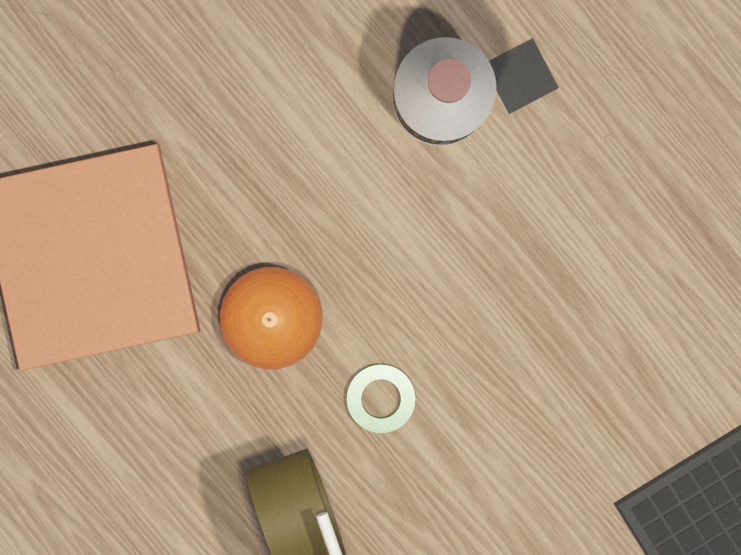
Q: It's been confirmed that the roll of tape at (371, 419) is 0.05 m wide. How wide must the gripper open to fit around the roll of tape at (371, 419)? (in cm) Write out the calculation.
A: Actual size = 5.0 cm (given)
So the width is 5.0 cm.
